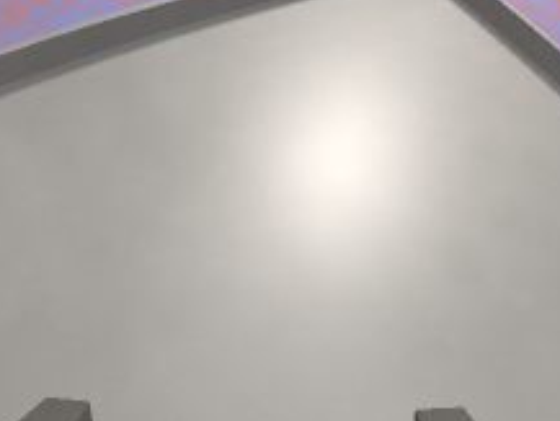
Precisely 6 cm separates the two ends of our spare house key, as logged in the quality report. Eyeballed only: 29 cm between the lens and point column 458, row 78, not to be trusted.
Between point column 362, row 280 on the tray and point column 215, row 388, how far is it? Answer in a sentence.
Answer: Measured point to point, point column 362, row 280 on the tray and point column 215, row 388 are 6 cm apart.
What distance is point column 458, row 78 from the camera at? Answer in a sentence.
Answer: Measured from the camera, point column 458, row 78 is 24 cm away.
